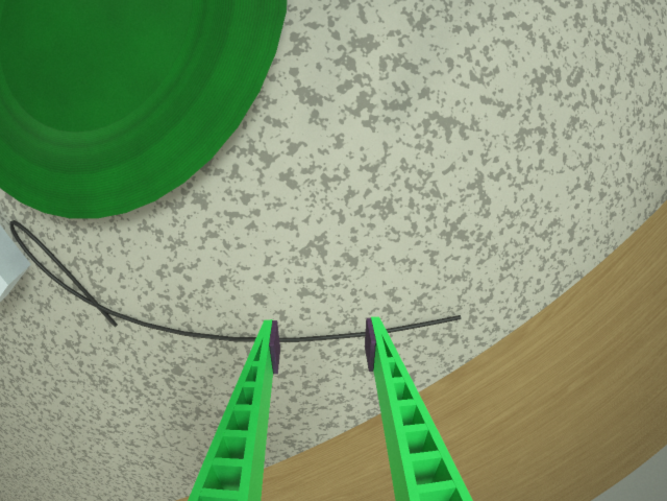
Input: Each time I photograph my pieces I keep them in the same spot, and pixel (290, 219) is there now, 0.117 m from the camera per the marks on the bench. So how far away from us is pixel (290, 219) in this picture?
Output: 0.117 m.
